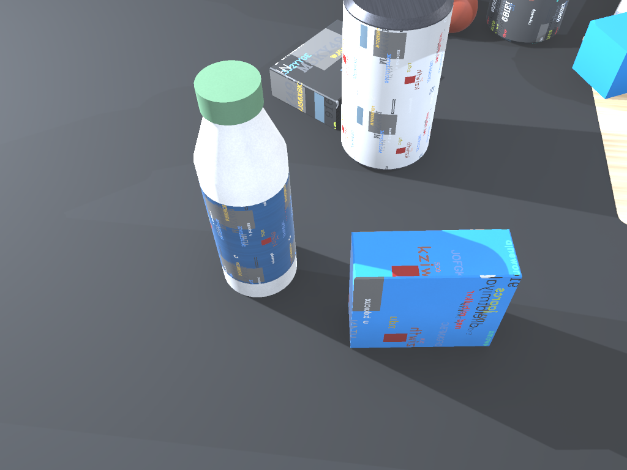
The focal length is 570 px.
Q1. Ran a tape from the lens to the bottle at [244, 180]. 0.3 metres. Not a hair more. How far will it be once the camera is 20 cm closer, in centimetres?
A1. That would be 10 cm.

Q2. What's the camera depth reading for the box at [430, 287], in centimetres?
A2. Measured from the camera, the box at [430, 287] is 30.7 cm away.

